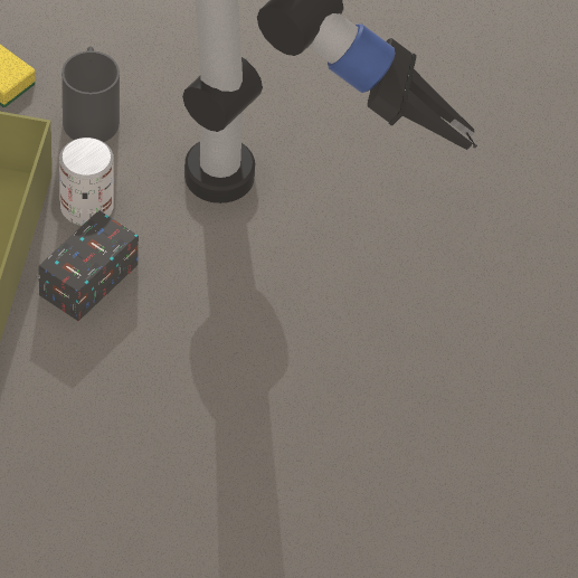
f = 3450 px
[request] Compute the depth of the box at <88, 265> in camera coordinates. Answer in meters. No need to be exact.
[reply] I'd estimate 4.6m.
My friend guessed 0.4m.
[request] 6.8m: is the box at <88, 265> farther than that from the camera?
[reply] no
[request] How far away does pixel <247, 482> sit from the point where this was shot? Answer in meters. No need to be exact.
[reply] Roughly 4.5m.
